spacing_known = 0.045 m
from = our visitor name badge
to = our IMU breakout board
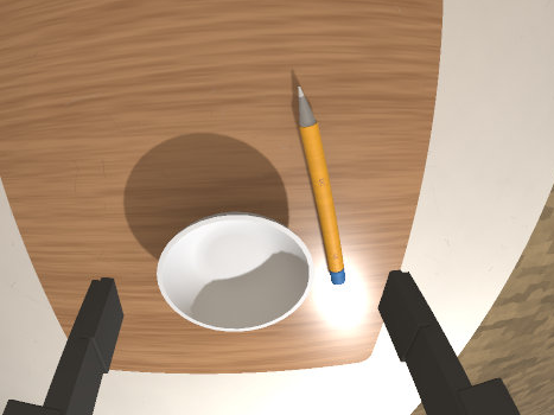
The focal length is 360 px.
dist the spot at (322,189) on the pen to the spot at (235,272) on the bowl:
0.081 m
